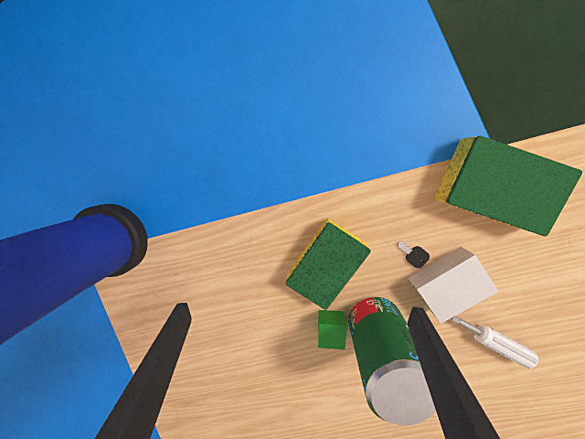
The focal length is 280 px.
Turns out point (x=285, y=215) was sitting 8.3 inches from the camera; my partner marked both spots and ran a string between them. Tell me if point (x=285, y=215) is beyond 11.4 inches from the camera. no
